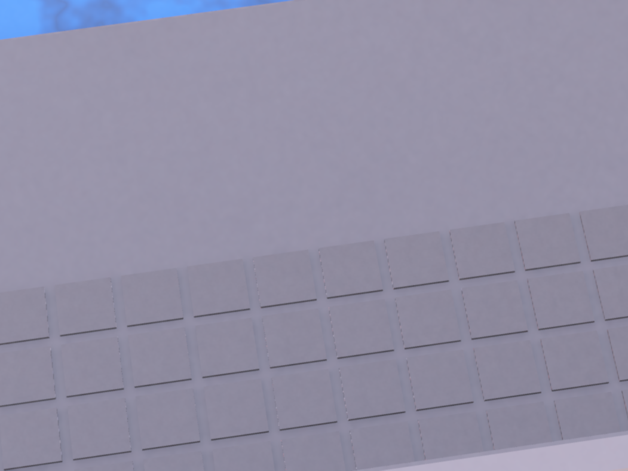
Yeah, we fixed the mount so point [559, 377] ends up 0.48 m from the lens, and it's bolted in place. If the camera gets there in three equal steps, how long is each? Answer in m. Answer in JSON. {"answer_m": 0.16}
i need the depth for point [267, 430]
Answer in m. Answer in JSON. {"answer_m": 0.48}
